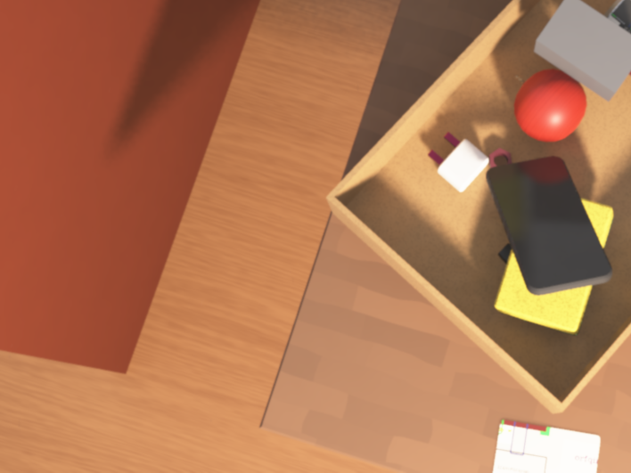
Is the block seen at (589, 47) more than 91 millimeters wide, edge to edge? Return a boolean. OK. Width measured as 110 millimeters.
true
